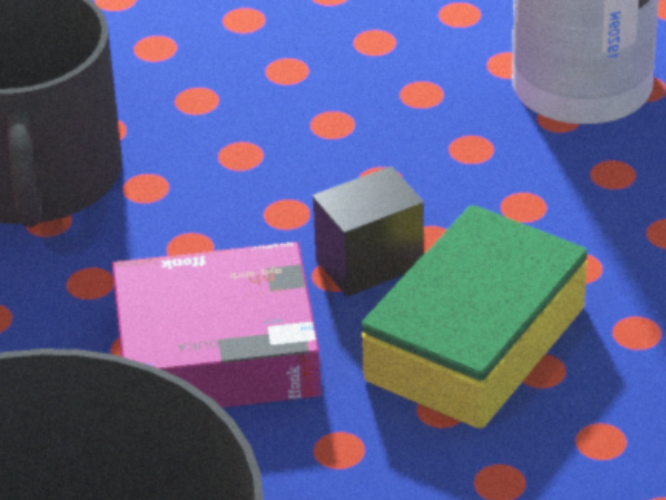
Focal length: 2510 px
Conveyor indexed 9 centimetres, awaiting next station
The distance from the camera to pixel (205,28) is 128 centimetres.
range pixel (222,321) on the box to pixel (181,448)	11 centimetres
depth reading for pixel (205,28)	128 centimetres
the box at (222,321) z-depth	107 centimetres
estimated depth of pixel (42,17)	119 centimetres
